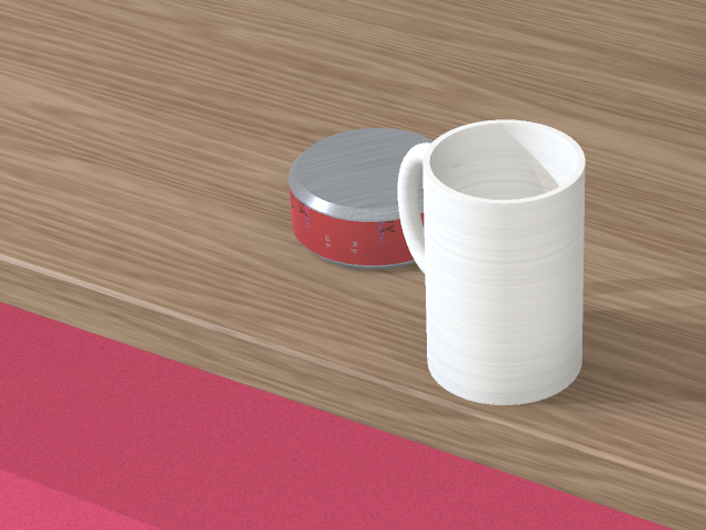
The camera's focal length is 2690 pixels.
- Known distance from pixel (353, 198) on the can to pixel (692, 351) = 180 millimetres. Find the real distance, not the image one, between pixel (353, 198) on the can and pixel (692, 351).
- 180 millimetres
